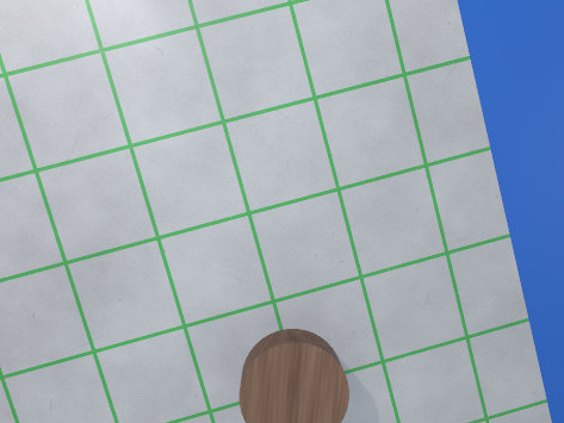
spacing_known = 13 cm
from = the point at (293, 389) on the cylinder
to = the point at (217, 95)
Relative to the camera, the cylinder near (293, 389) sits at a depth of 19 cm.
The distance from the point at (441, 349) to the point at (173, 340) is 12 cm.
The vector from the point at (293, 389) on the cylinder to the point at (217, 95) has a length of 13 cm.
